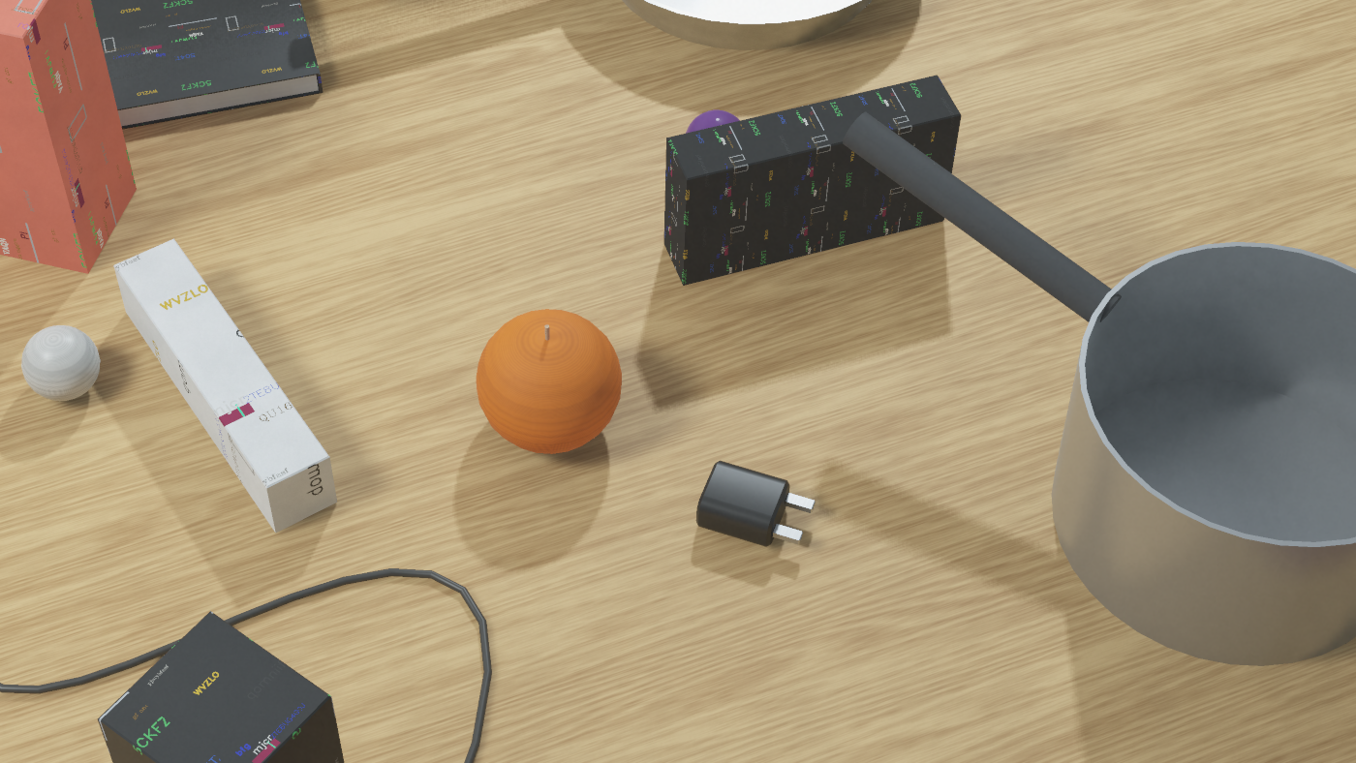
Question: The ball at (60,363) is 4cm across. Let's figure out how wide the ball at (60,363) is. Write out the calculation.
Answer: Actual span: about 4.0 cm (from the question)
There's nothing to calculate: the width is 4.0 cm.
